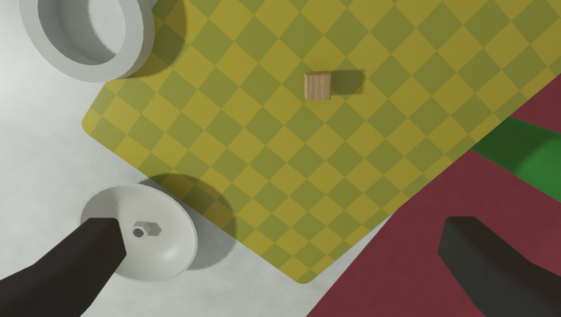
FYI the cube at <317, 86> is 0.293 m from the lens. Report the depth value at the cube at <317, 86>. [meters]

0.293 m

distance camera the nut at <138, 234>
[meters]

about 0.382 m

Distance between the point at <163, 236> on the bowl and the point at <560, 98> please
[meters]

about 1.664 m

